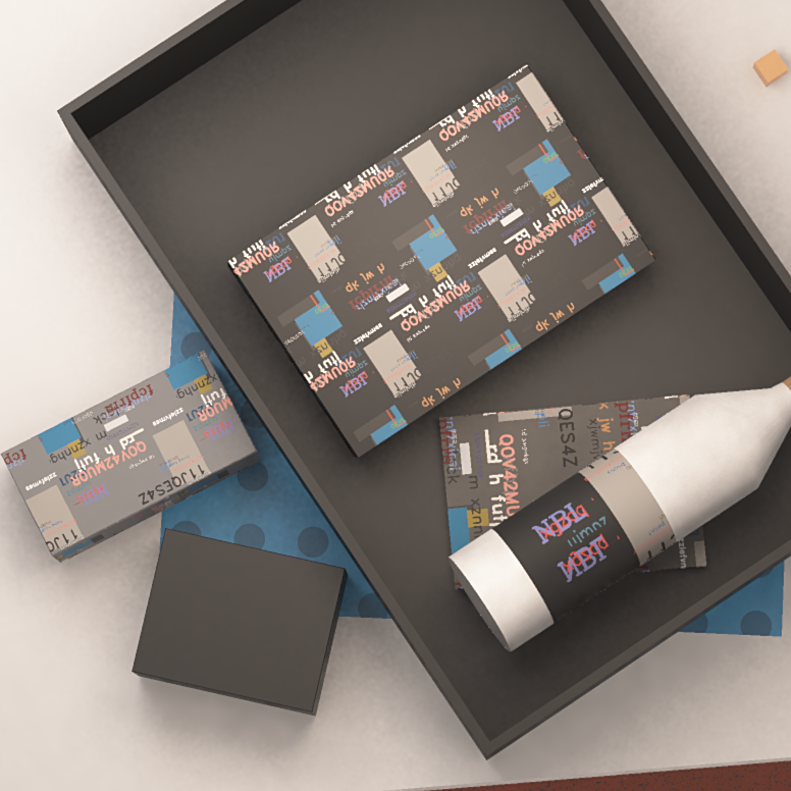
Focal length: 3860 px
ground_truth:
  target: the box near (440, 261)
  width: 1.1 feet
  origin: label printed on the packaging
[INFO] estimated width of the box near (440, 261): 1.1 feet.
